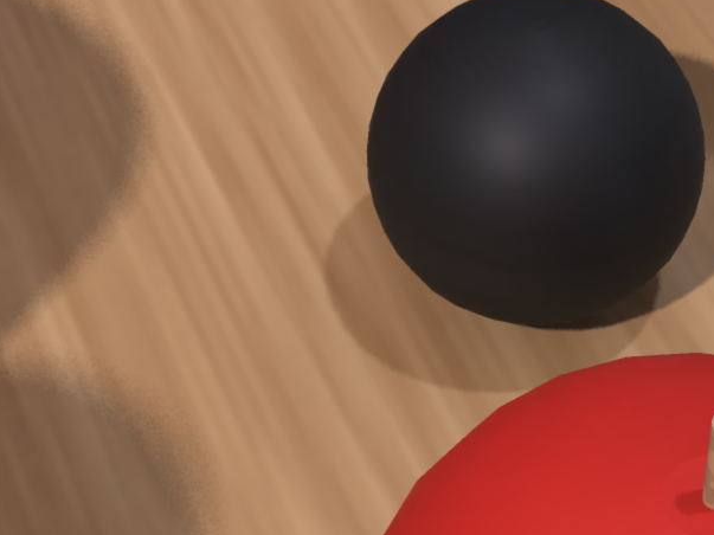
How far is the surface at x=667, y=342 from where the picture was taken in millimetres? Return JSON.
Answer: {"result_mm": 289}
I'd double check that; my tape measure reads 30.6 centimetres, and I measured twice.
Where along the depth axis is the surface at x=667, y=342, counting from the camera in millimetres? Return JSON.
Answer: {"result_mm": 306}
